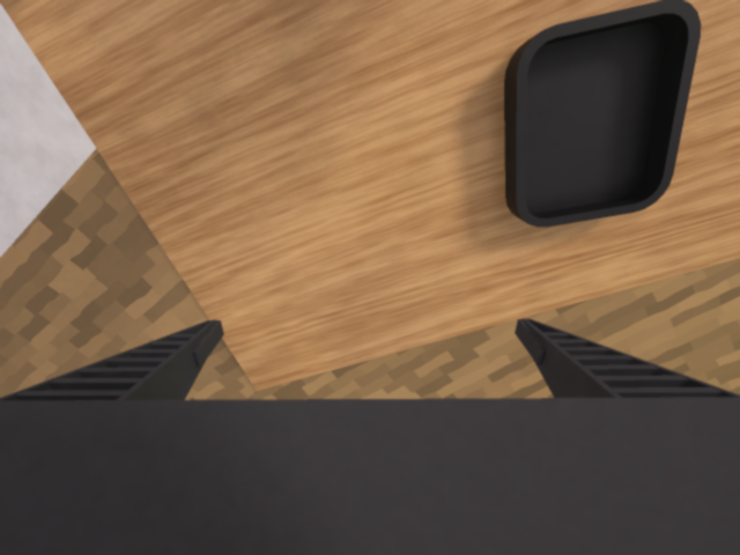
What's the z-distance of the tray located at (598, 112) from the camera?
169mm

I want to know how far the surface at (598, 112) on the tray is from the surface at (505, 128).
48mm

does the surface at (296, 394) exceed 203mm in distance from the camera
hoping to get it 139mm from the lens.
yes

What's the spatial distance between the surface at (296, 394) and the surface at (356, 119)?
215mm

